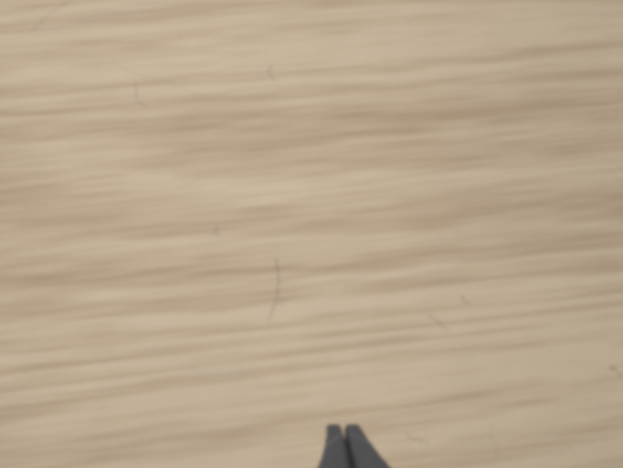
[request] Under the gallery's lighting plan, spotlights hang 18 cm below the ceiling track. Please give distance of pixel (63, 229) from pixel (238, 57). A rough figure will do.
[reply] about 10 cm
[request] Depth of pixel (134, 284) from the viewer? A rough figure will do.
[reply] about 21 cm
